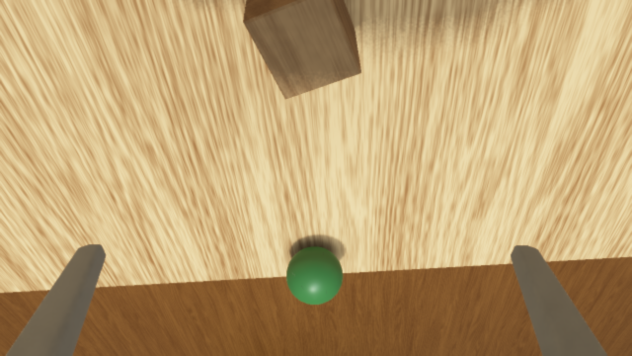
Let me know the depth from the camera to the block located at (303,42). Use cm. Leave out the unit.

16.4

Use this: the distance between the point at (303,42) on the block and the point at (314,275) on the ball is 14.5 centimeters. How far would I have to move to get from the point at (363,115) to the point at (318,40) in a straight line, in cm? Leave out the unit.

6.8

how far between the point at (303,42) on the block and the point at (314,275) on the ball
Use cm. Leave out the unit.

14.5

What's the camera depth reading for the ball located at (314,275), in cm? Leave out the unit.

27.2

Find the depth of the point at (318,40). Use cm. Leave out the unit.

16.4

